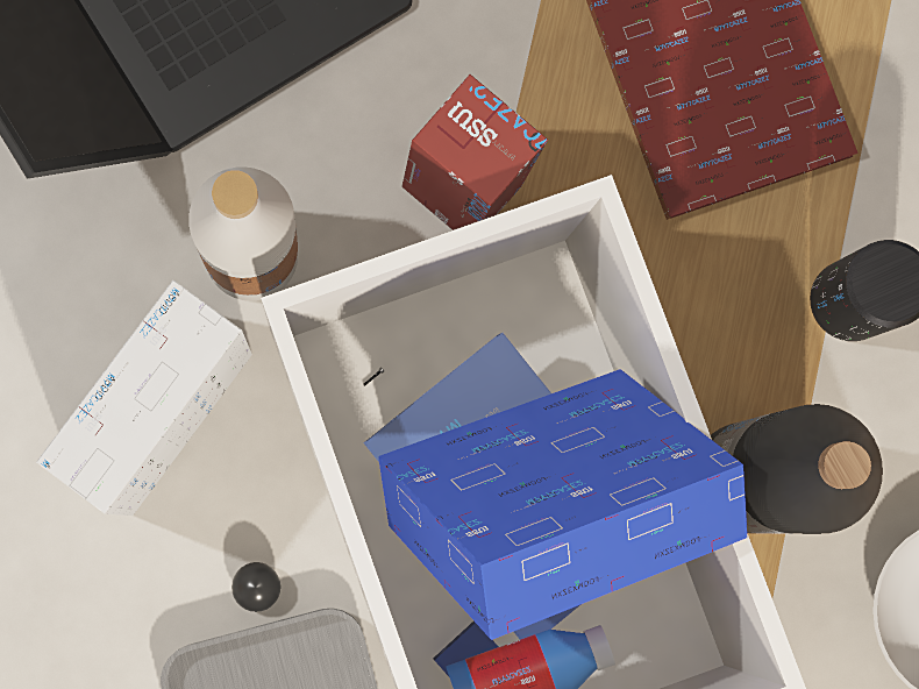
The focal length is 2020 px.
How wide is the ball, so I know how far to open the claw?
0.04 meters.

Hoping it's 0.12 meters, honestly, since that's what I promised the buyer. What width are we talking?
0.04 meters.

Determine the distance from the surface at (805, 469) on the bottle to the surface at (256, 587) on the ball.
0.45 meters.

